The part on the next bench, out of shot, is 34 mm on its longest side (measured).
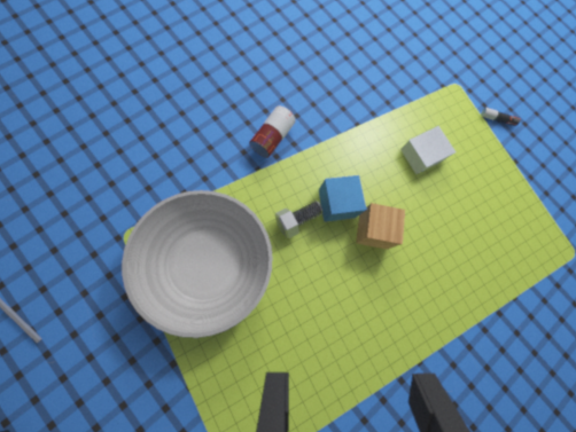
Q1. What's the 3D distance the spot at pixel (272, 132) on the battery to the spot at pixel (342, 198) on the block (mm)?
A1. about 98 mm

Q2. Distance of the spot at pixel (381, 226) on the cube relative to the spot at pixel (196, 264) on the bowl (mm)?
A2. about 179 mm

